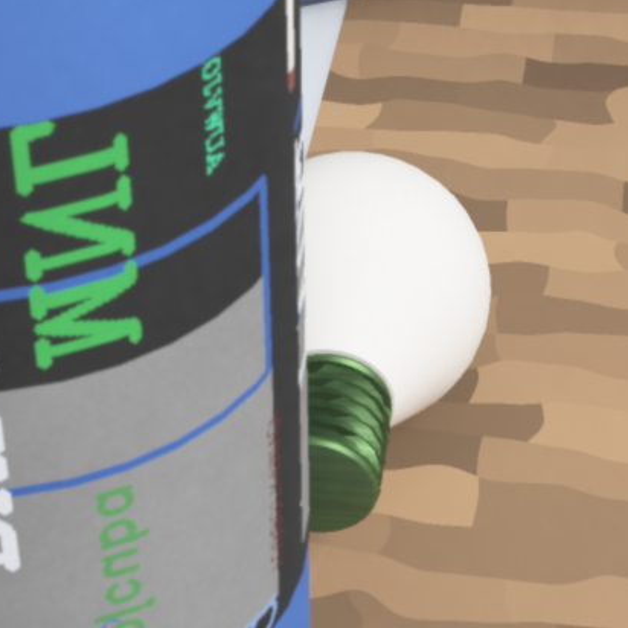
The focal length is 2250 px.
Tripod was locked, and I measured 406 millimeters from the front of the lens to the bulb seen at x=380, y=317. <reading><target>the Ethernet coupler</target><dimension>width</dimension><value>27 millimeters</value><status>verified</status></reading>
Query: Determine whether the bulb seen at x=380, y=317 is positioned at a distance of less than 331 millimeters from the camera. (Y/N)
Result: N
